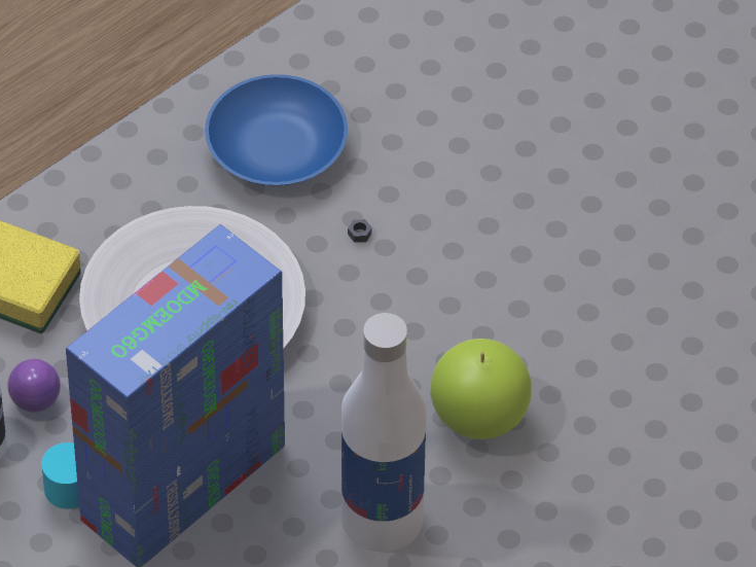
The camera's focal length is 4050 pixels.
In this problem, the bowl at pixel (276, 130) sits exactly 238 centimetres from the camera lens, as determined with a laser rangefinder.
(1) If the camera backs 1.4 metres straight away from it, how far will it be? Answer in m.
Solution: 3.78 metres.
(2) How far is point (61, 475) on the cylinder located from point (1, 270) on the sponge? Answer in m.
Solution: 0.15 metres.
